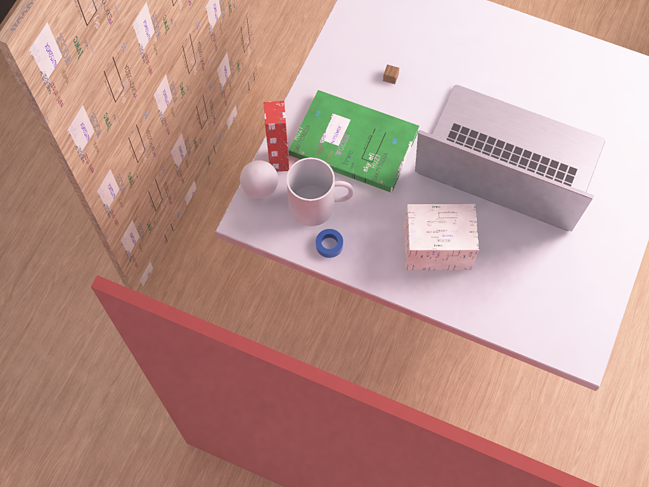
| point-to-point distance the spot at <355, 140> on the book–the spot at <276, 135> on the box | 20 cm |
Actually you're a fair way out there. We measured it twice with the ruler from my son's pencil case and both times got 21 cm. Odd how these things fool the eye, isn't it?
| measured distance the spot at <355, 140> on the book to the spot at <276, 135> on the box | 21 cm |
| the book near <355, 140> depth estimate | 203 cm |
